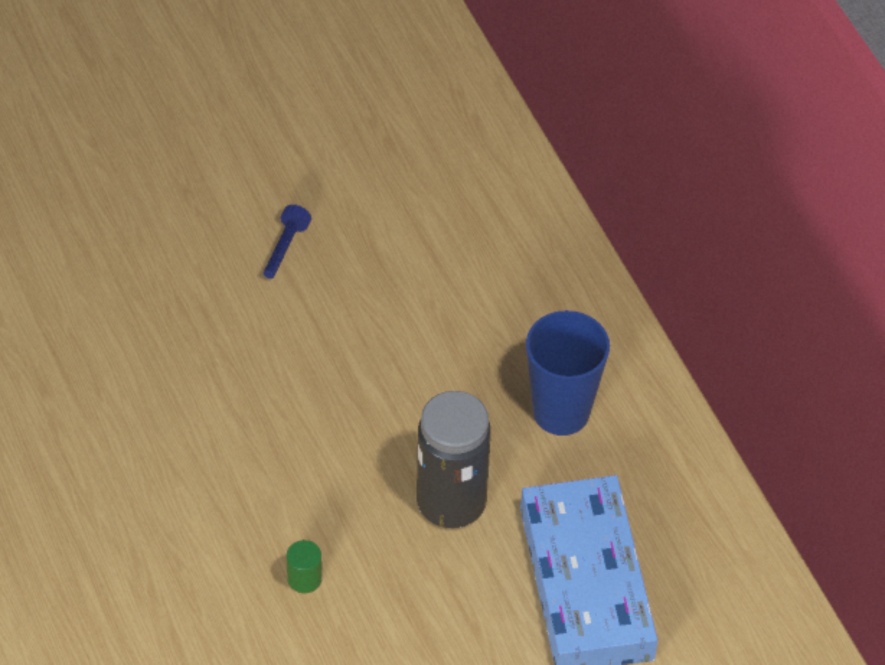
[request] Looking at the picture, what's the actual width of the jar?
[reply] About 0.06 m across.
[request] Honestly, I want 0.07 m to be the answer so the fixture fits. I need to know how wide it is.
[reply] Something like 0.06 m.
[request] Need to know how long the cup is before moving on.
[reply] It comes to about 0.12 m.
